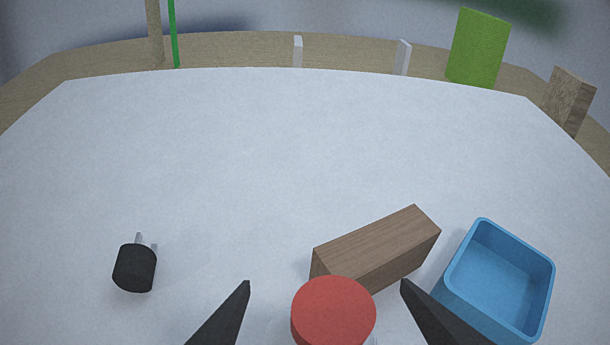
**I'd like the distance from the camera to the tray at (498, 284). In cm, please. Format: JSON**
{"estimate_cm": 26}

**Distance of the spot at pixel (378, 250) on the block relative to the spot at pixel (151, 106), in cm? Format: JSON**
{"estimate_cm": 50.5}

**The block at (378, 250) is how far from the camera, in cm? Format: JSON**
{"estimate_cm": 23}

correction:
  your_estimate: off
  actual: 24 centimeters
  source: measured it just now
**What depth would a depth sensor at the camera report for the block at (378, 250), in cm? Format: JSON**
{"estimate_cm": 24}

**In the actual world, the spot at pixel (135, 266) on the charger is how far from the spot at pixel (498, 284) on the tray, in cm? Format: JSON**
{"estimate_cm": 37.6}

